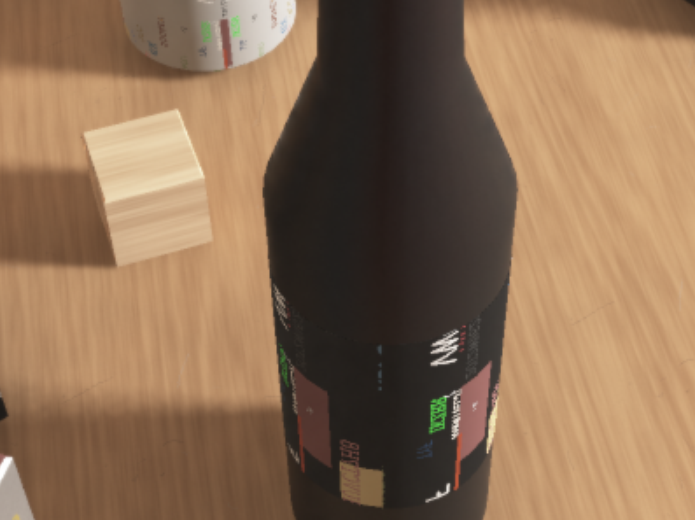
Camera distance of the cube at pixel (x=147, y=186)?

50.4 cm

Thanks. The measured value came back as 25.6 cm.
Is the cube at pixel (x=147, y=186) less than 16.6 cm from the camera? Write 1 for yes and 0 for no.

0

